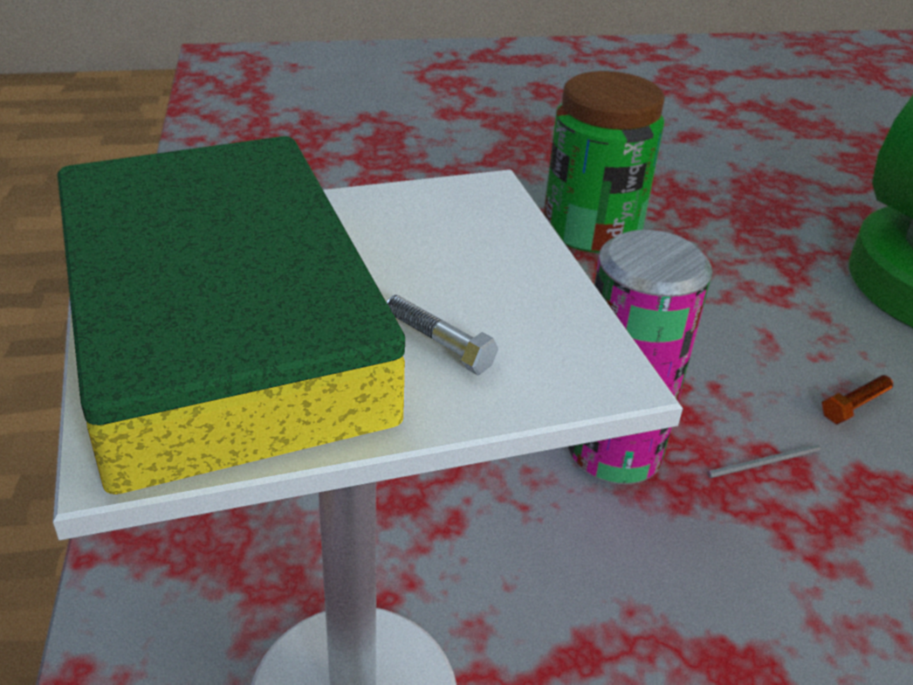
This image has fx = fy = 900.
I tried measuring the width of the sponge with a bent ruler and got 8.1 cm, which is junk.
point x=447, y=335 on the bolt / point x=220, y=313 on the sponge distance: 6 cm
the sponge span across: 6.9 cm
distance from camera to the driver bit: 50.2 cm
